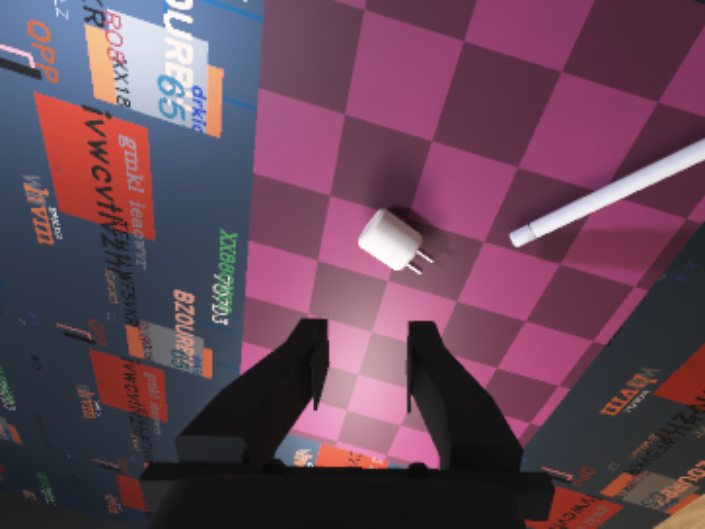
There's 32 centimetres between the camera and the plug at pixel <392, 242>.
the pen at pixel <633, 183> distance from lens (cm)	26.9
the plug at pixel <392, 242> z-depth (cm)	32
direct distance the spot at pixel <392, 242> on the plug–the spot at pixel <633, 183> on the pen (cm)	19
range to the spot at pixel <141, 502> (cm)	79
